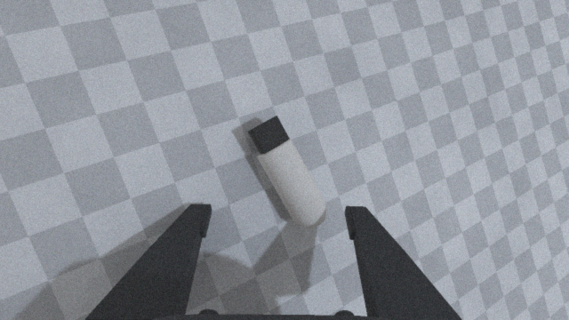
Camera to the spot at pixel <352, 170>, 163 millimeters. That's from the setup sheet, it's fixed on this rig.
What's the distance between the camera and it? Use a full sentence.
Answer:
Relative to the camera, the spot at pixel <352, 170> sits at a depth of 163 millimeters.
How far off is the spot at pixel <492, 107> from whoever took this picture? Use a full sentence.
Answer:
The camera sees the spot at pixel <492, 107> at a depth of 202 millimeters.
